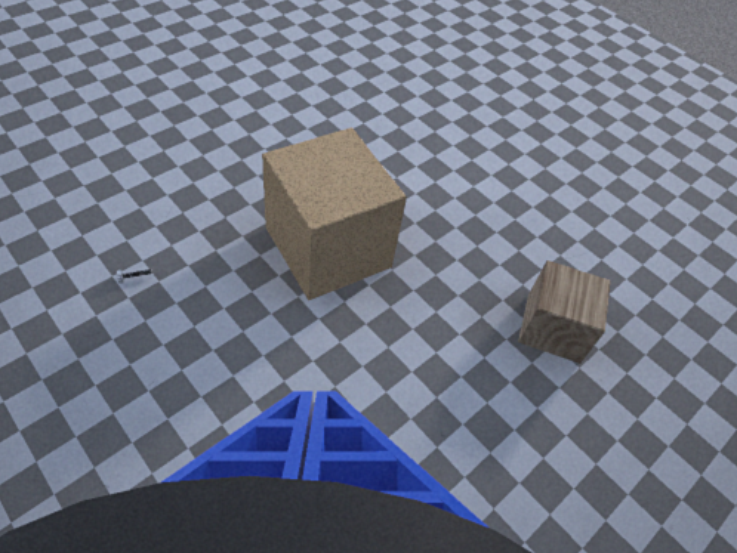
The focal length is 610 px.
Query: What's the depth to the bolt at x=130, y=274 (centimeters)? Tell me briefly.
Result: The camera is 43.1 centimeters from the bolt at x=130, y=274.
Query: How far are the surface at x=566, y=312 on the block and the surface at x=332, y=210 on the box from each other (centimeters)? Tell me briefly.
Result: Straight line: 16.6 centimeters.
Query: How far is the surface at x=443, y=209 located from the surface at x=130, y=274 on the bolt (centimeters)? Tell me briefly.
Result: It's about 25 centimeters.
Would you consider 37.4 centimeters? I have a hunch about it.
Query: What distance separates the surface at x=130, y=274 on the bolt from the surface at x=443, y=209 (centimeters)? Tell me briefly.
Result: Around 25 centimeters.
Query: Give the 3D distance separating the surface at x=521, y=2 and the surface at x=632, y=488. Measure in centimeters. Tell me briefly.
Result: Approximately 57.4 centimeters.
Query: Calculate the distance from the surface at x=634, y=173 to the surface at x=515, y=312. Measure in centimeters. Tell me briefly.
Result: About 20.9 centimeters.
